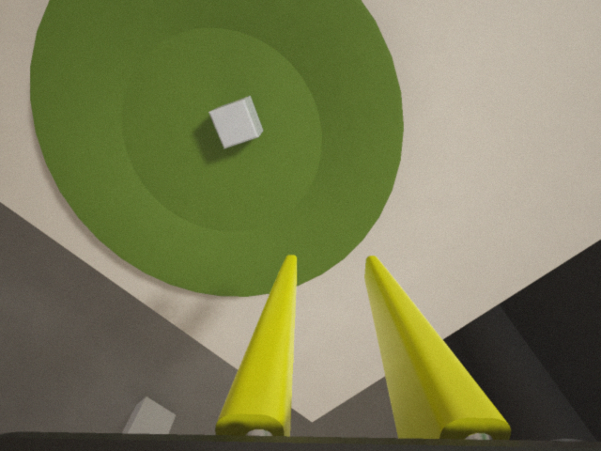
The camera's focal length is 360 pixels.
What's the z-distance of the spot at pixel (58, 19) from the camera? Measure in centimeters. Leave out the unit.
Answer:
19.8
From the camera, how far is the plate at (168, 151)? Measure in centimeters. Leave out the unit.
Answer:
23.9
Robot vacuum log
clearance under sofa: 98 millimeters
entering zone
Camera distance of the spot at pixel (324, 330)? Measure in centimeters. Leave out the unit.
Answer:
30.3
